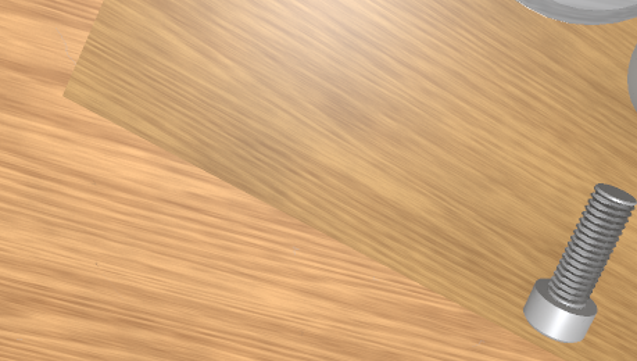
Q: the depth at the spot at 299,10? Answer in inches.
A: Depth: 11 in.
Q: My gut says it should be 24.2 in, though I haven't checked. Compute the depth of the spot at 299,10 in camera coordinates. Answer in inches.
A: Roughly 11 in from the viewpoint.
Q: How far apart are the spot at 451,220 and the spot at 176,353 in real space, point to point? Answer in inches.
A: About 6.2 in apart.
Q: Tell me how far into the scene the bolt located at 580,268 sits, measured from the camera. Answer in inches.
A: It's about 11.3 in away.
